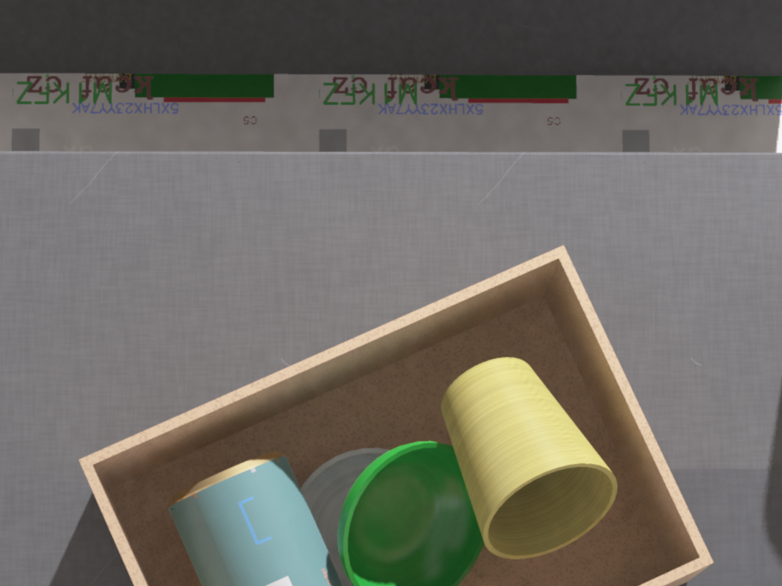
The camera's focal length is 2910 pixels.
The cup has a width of 0.07m.
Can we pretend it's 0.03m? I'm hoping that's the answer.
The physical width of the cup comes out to 0.07m.
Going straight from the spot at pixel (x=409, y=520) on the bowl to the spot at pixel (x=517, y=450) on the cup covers 0.12m.
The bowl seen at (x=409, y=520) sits 1.71m from the camera.
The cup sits 1.61m from the camera.
